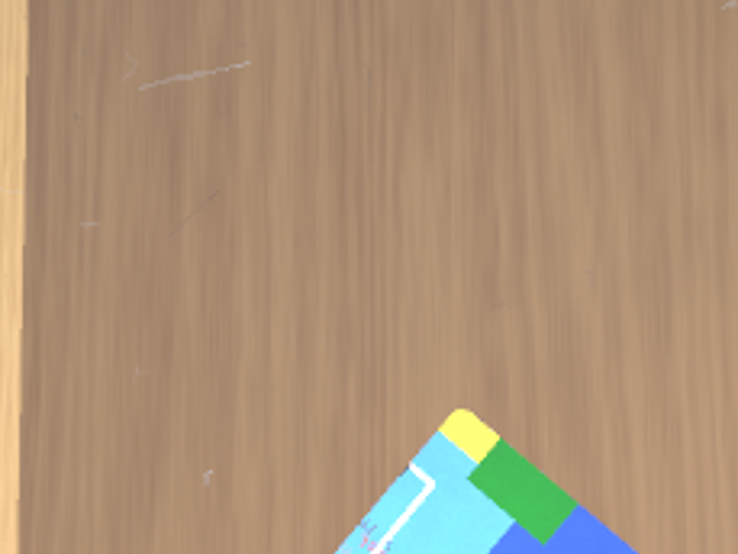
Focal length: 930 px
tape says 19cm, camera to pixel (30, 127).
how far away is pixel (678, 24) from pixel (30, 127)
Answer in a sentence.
The segment joining pixel (30, 127) and pixel (678, 24) has a length of 12.5cm.
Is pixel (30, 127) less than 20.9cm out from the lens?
yes
